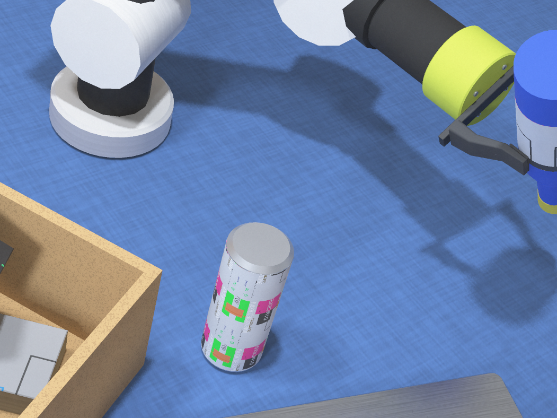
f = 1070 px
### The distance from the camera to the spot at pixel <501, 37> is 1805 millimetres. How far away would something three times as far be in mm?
5415 millimetres

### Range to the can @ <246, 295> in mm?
1113 millimetres

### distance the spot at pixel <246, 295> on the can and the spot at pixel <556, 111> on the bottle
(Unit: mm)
363 millimetres

